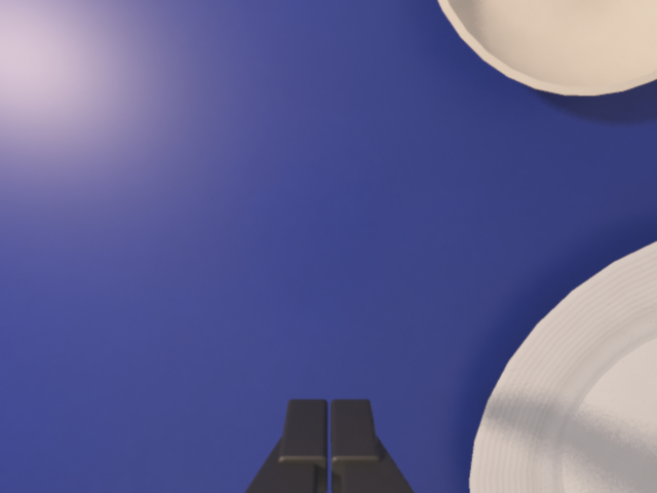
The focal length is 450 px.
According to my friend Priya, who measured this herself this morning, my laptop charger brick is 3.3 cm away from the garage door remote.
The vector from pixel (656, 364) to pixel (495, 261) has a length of 9.8 cm.
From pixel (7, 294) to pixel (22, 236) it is 2.9 cm.
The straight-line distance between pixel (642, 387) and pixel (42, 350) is 29.3 cm.
